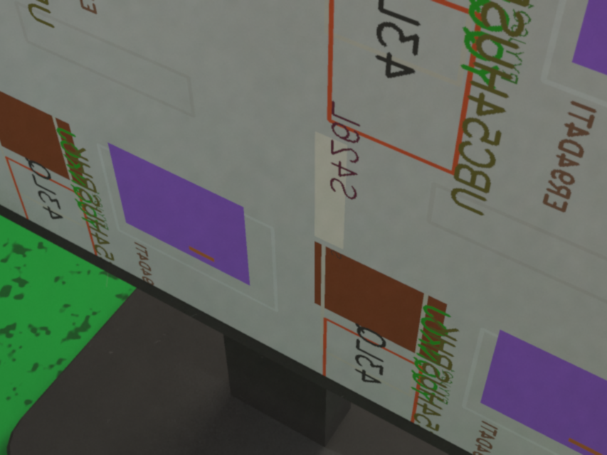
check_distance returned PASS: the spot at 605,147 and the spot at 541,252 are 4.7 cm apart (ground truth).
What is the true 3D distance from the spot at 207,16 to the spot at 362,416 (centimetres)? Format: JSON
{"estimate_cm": 25.7}
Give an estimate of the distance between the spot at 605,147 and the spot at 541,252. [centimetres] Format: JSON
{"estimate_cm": 4.7}
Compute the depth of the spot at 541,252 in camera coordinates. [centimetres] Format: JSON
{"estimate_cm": 27.7}
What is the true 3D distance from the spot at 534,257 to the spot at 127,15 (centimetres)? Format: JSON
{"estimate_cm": 14.4}
